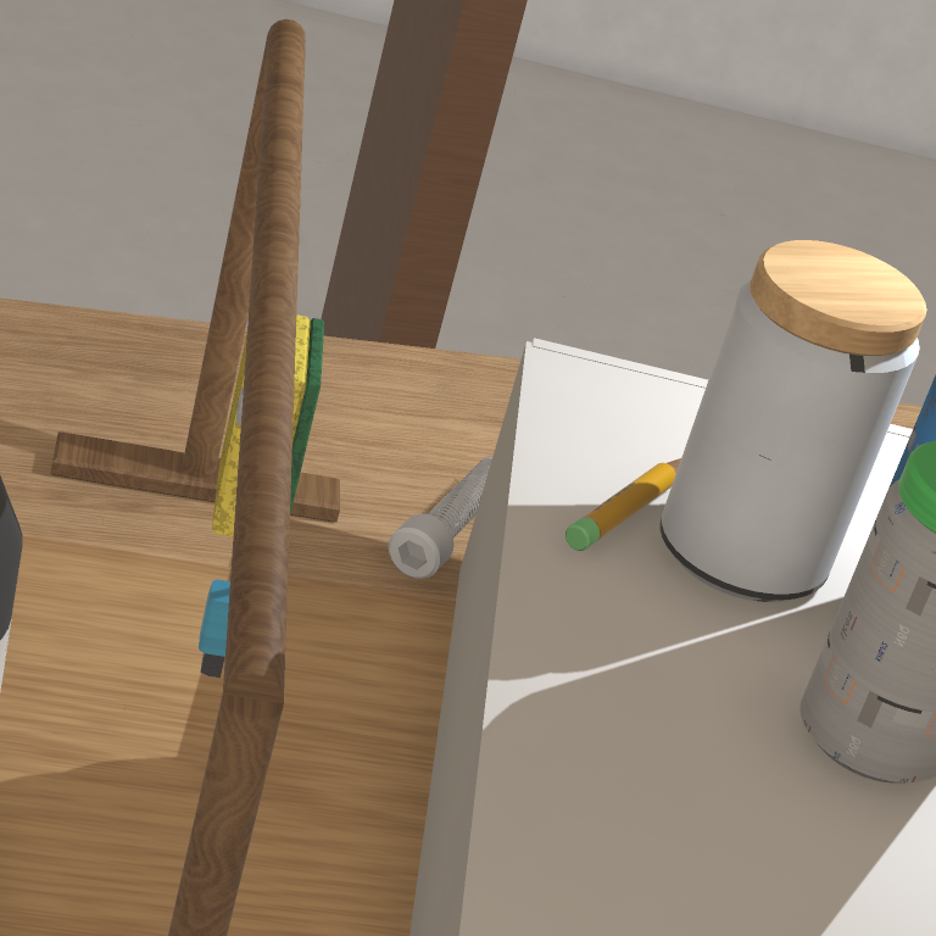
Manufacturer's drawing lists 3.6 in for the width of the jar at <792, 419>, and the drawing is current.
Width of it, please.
3.6 in.
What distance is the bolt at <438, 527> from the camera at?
56.2 in.
